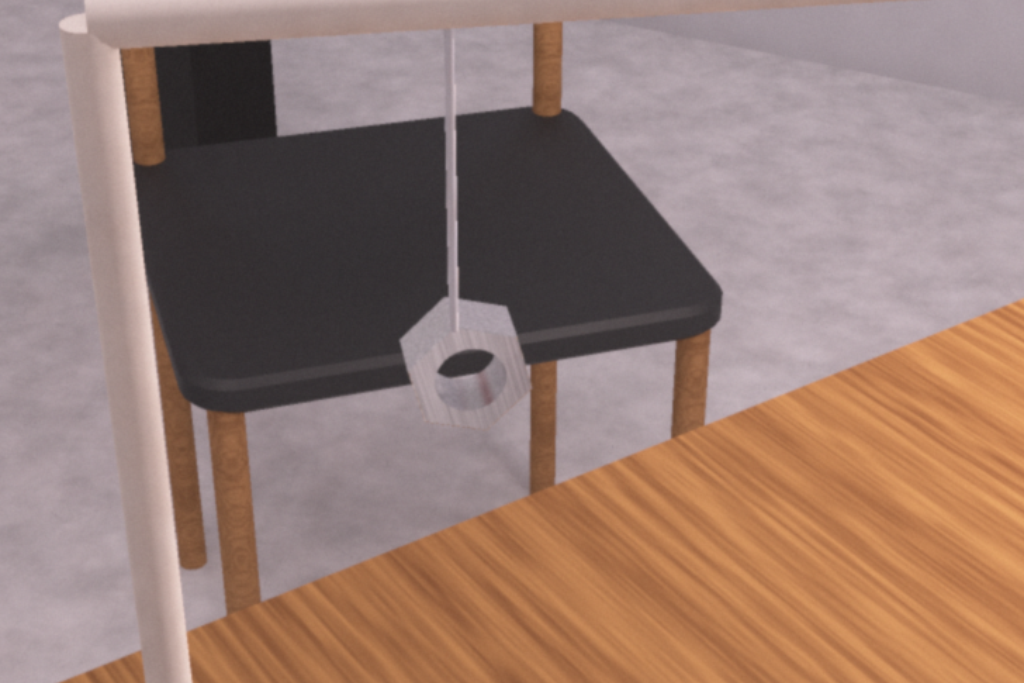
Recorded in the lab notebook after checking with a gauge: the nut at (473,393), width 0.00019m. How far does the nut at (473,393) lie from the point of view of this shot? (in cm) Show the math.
0.00019m can't be right, so I'll go by the picture.
Real size ≈ 2.6 cm
Endpoints: (411, 382), (519, 346)
Size in pixels = √((519 − 411)² + (382 − 346)²) = 114 px
Focal length ≈ 1830 px
Distance = focal length × real size / size in pixels = 1830 × 2.6 / 114 = 41.7 cm
